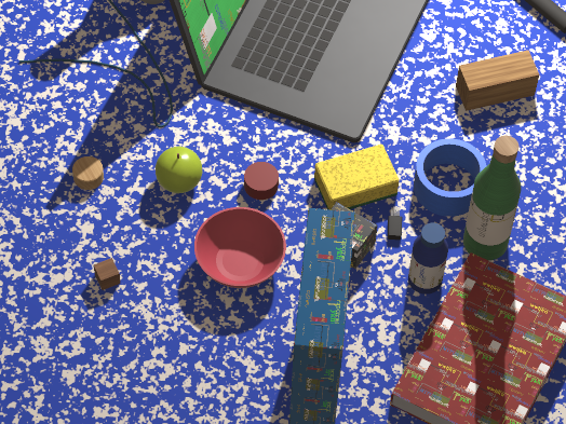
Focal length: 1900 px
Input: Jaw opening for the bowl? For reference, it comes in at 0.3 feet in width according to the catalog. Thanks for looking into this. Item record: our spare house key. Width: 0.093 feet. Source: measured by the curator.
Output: 0.3 feet
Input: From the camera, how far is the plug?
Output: approx. 6.8 feet
